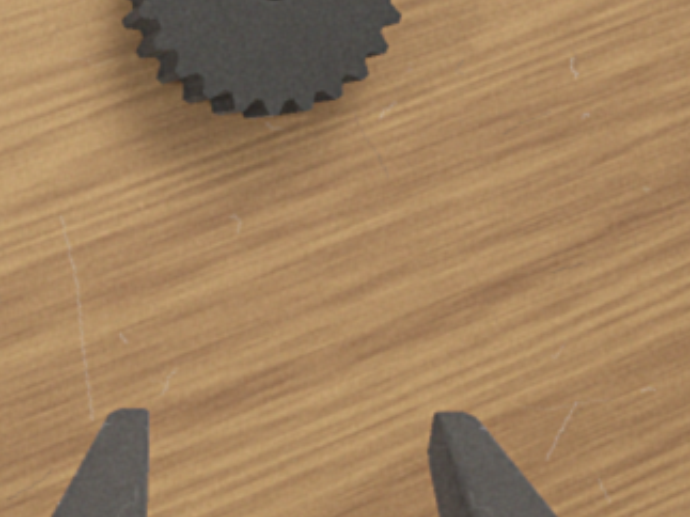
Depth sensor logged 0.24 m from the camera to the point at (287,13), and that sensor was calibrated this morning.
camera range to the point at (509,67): 0.281 m
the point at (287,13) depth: 0.24 m
